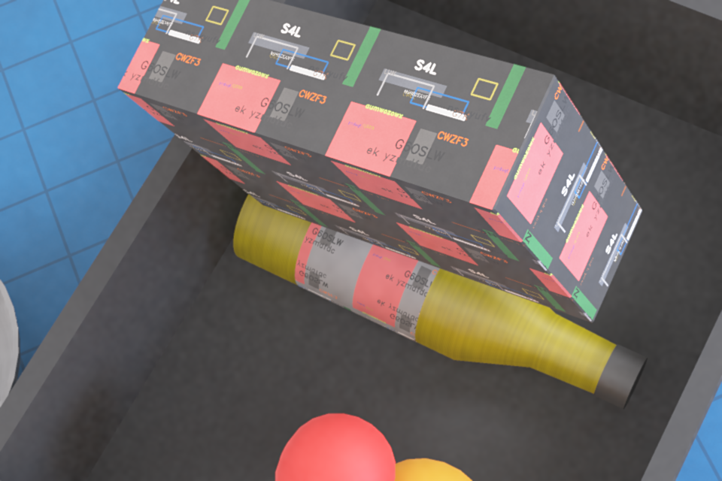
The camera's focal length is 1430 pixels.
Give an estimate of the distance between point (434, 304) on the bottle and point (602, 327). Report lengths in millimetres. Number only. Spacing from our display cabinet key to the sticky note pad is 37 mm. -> 107
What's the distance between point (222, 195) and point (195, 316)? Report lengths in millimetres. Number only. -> 76
